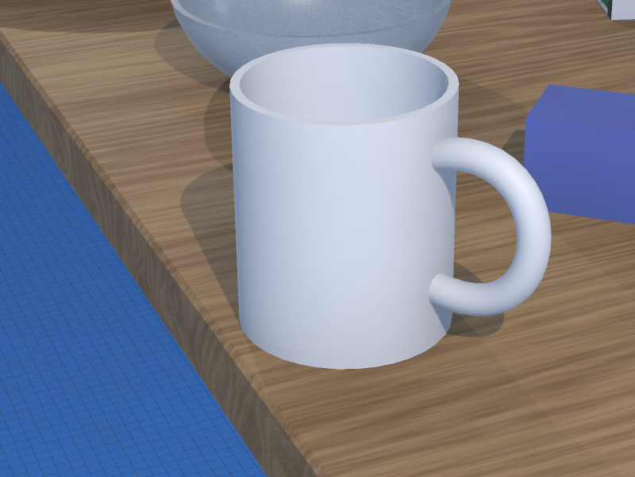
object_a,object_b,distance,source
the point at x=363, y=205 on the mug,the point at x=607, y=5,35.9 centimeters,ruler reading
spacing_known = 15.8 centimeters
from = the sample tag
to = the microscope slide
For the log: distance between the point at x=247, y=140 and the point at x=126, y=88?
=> 24.3 centimeters
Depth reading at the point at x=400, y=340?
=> 46.7 centimeters
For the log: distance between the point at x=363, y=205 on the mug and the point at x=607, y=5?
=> 35.9 centimeters
